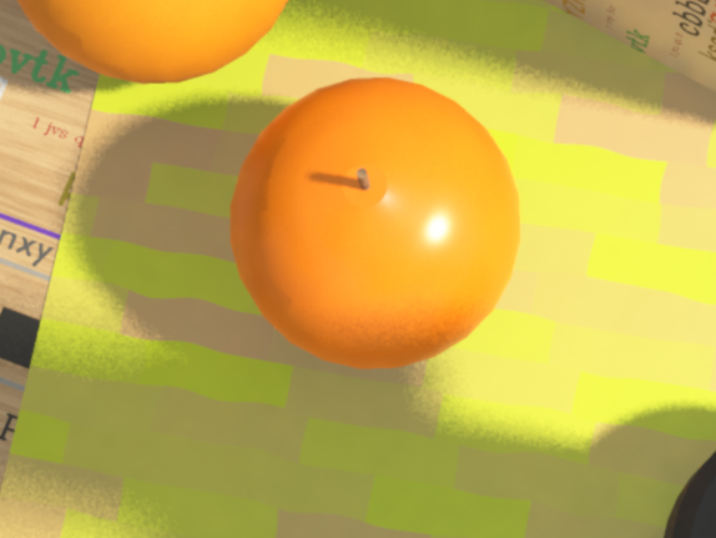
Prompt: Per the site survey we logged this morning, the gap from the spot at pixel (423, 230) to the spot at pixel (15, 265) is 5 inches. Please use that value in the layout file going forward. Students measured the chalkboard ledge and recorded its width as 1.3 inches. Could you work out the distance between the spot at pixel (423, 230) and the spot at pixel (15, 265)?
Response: 5 inches

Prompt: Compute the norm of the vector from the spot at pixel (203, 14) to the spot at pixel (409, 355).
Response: 4 inches

